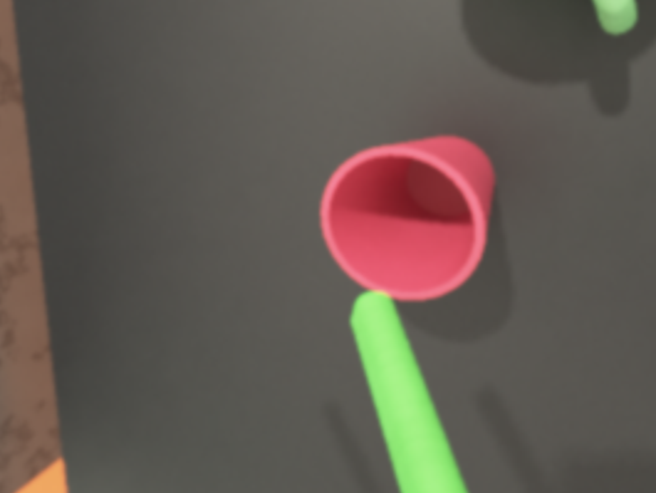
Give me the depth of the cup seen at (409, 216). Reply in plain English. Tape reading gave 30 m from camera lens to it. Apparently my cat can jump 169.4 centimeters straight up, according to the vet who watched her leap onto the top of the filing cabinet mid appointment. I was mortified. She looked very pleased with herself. That 30 m doesn't fit this picture. I'd estimate 29.5 centimeters.
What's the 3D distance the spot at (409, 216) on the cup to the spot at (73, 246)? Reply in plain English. About 35.6 centimeters apart.
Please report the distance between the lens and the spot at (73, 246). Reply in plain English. It's about 47.3 centimeters away.
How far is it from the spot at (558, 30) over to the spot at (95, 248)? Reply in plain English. Just about 40.7 centimeters.
